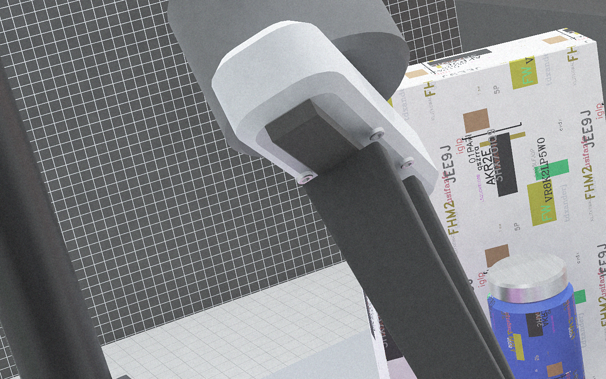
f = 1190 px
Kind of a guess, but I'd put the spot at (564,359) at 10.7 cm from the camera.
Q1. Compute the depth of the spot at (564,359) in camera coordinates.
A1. 83.1 cm

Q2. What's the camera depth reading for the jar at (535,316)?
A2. 81.6 cm

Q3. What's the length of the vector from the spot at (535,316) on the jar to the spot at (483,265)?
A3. 9 cm

